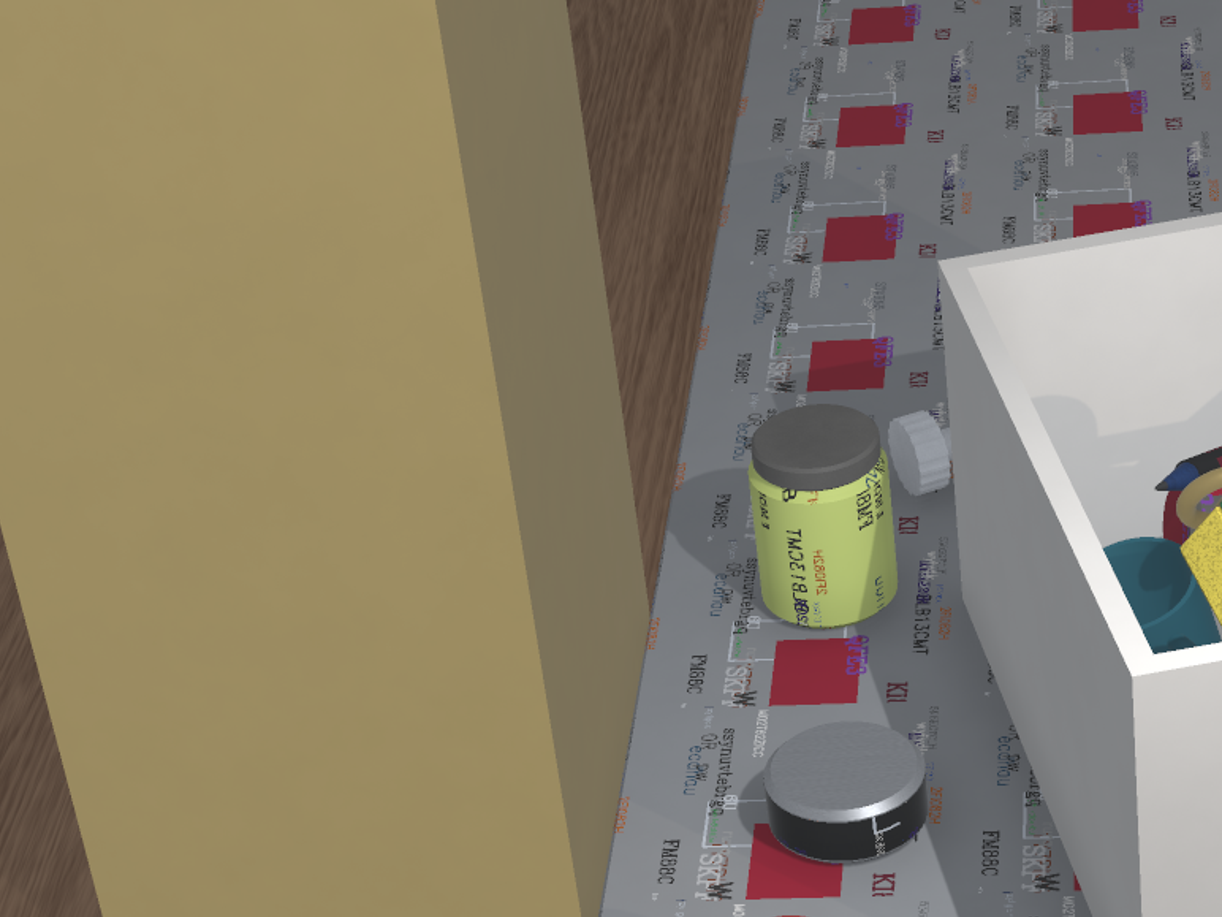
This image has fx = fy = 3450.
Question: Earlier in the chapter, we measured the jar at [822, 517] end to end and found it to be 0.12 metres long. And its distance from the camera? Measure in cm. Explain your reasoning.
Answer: Physical span = 12.0 cm (as stated)
Edge pixels: (812, 404), (832, 628)
Apparent span = √((832 − 812)² + (628 − 404)²) = 225 px
Depth = focal length × physical span ÷ apparent span = 3450 × 12.0 ÷ 225 = 184.0 cm
